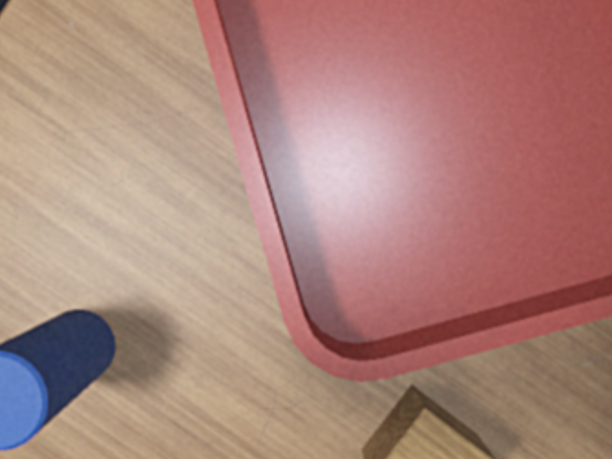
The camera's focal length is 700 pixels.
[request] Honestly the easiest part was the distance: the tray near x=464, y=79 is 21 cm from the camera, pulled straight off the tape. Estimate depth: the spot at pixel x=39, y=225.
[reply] 21 cm
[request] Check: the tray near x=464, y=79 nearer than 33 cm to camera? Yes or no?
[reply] yes
